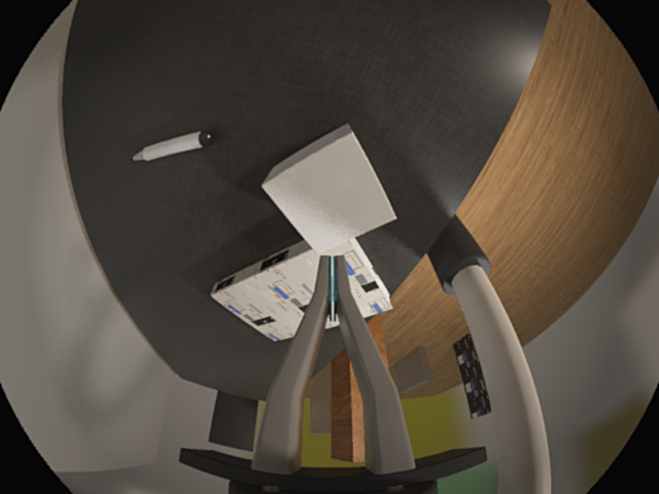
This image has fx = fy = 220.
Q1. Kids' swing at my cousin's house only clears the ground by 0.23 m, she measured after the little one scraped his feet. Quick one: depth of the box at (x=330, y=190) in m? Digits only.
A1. 0.18

